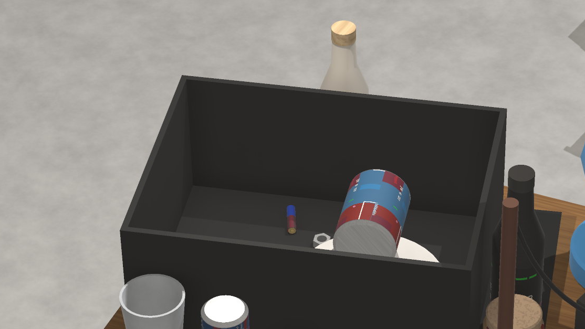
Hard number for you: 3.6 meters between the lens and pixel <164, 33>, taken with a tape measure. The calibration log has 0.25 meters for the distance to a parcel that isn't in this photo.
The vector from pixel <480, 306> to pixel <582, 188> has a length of 1.12 meters.
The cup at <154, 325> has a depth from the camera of 2.11 meters.
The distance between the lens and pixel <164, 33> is 3.6 meters.
